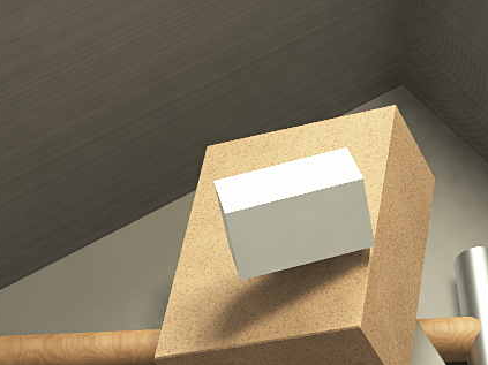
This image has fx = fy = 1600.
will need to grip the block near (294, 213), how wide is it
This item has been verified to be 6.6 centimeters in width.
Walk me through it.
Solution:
Real span ~ 6.6 cm (as stated)
No estimate is needed, so the answer is 6.6 cm.
